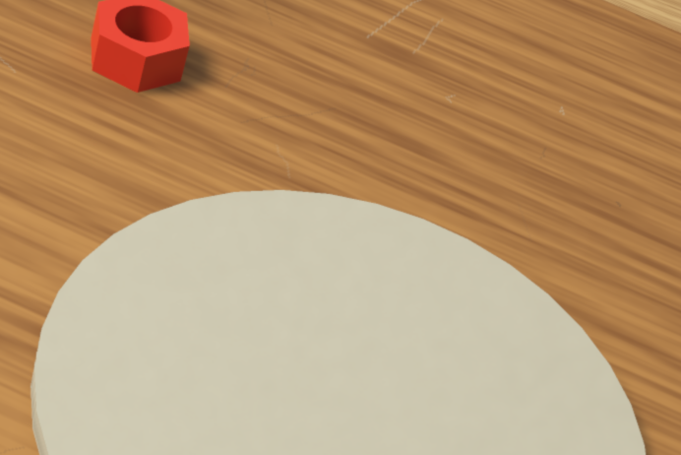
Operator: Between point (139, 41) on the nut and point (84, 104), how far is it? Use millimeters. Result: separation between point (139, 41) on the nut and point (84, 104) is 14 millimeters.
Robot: Using the given value, 14 millimetres.
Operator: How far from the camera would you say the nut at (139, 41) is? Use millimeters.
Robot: 320 millimetres.
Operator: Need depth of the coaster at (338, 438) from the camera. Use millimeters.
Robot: That's 273 millimetres.
